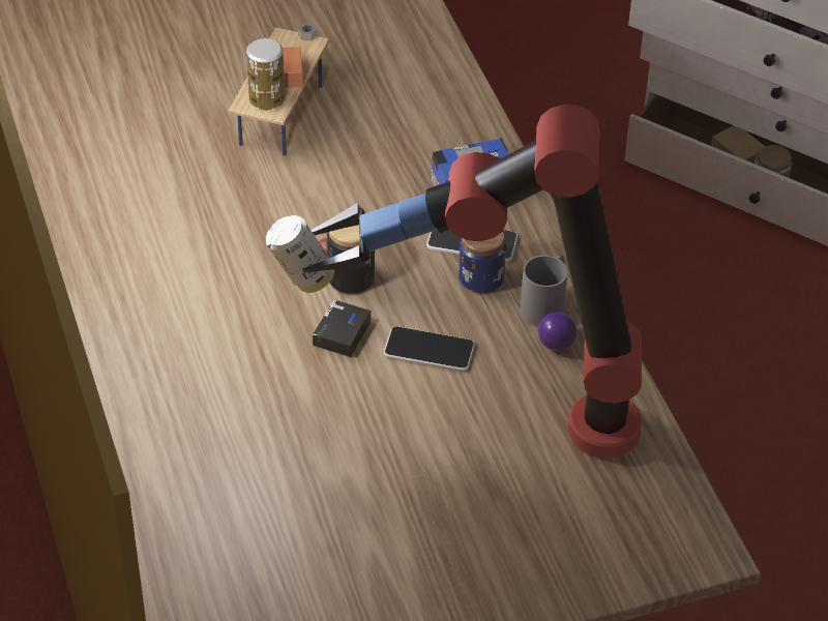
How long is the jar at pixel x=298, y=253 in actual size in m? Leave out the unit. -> 0.13
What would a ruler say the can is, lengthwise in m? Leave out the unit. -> 0.13
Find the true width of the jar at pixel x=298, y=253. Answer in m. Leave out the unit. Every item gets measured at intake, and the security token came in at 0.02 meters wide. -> 0.07
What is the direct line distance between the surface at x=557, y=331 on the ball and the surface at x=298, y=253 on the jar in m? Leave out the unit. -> 0.57
